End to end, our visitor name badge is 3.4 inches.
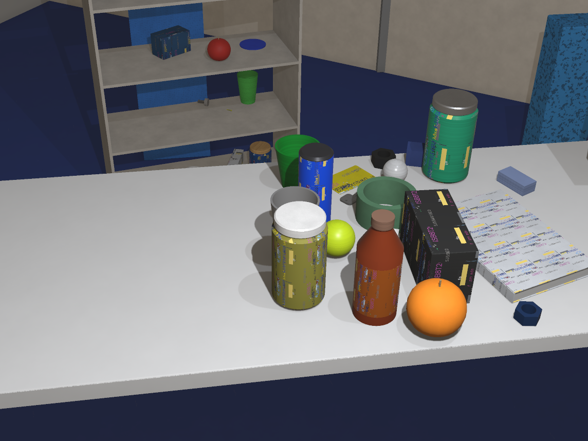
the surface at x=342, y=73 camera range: 153.3 inches.
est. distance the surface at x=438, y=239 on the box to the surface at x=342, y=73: 113.9 inches.
